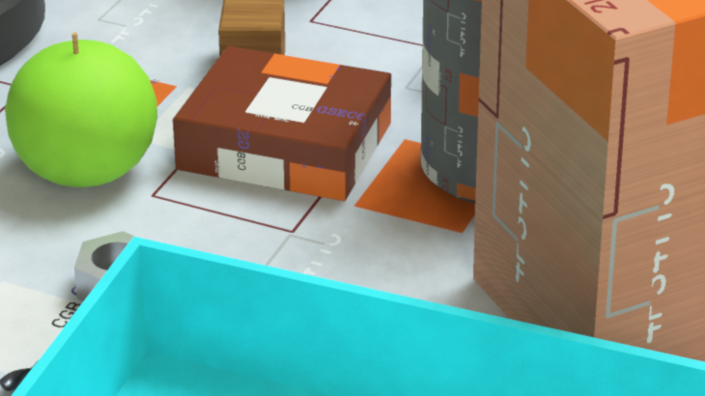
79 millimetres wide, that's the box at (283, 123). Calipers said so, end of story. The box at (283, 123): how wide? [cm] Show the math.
Real span: about 7.9 cm (your figure)
So the width is 7.9 cm.
